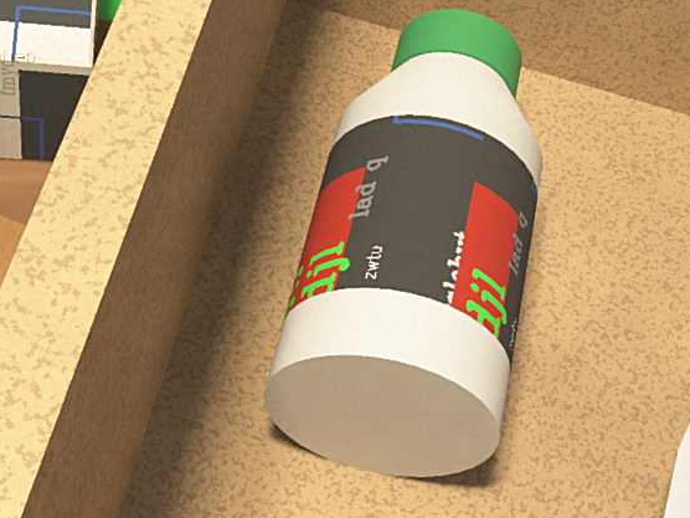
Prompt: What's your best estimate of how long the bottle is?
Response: 10.6 cm

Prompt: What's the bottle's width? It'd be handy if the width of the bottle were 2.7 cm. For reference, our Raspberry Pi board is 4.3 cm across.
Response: 4.5 cm

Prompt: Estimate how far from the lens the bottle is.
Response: 26.4 cm

